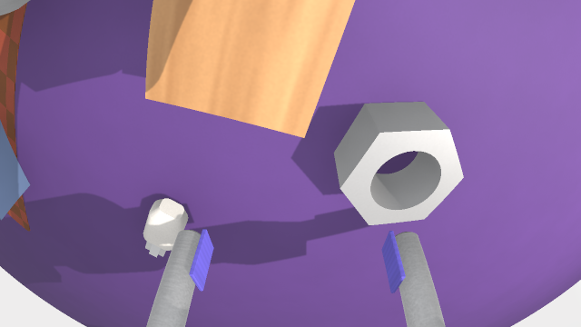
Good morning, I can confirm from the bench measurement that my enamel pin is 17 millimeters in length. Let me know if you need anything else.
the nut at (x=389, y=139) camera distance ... 70 millimeters
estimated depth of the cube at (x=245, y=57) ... 44 millimeters
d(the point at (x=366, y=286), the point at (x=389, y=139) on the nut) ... 129 millimeters
